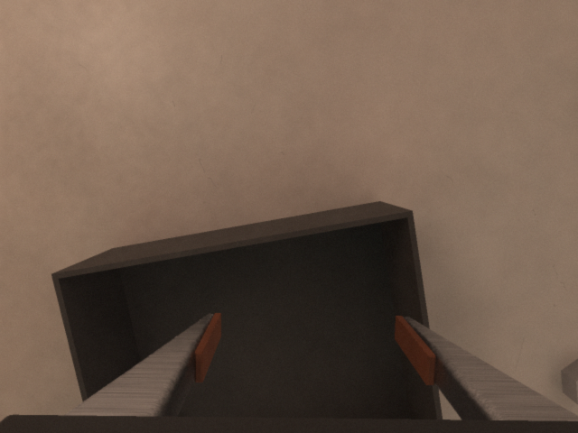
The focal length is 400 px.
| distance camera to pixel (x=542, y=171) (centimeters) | 23.5 |
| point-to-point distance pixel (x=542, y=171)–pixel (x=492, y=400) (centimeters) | 19.2 |
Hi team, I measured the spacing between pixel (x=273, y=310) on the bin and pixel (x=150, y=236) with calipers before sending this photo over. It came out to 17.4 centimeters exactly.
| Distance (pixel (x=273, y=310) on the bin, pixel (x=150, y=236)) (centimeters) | 17.4 |
